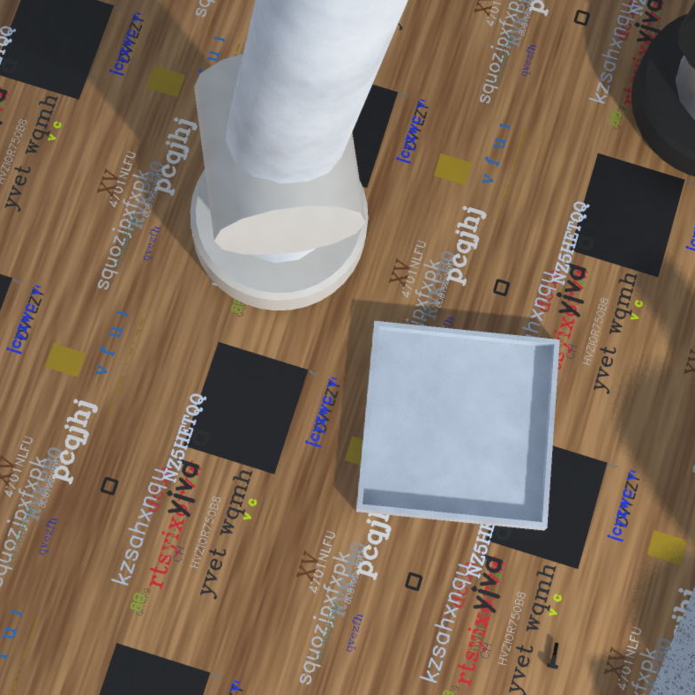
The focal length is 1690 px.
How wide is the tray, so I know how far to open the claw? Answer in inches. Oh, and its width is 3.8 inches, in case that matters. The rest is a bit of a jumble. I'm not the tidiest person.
3.8 inches

